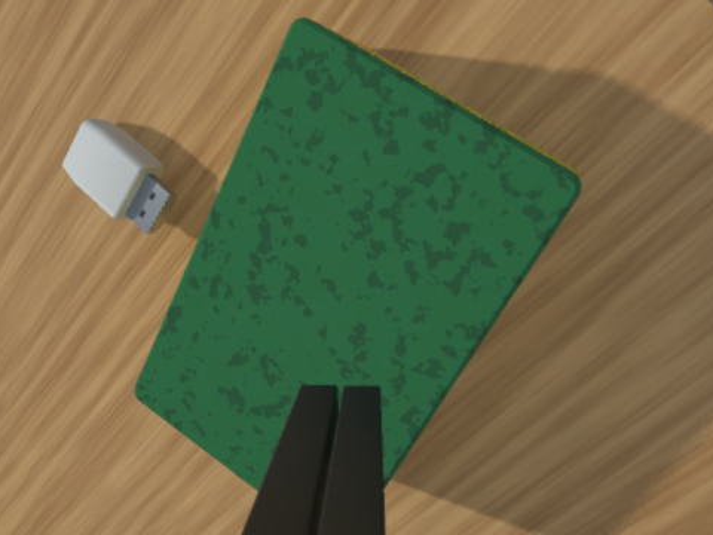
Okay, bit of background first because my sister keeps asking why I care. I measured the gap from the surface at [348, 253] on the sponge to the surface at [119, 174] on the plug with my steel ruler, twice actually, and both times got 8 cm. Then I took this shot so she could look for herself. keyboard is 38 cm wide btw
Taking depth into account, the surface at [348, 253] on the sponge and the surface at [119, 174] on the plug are 8 cm apart.
